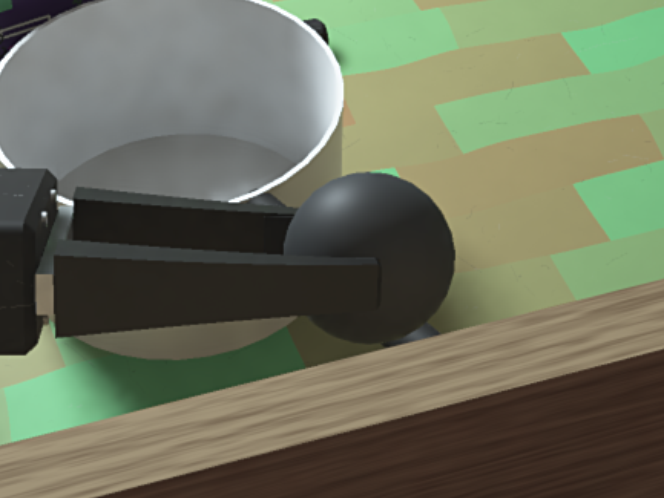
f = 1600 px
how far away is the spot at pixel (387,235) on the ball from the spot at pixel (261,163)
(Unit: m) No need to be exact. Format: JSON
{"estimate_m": 0.52}
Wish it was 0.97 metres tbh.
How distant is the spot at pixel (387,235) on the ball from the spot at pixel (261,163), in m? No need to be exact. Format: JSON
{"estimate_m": 0.52}
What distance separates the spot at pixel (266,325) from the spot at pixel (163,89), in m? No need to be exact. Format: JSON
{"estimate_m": 0.19}
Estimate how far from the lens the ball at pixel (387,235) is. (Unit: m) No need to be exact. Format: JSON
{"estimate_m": 0.5}
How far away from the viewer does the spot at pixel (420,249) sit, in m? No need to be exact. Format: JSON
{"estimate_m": 0.5}
